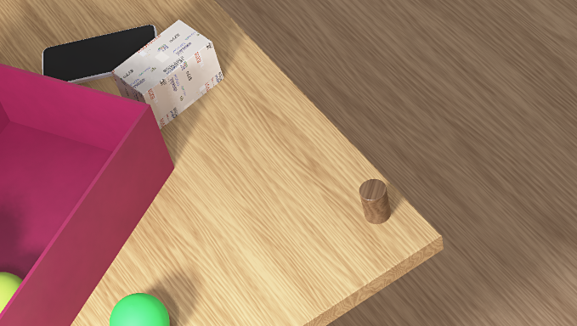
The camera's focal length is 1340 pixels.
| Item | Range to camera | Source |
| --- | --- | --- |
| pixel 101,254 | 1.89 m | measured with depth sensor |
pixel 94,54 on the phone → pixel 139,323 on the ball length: 0.59 m.
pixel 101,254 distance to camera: 1.89 m.
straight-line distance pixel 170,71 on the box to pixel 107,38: 0.23 m.
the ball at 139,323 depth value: 1.76 m.
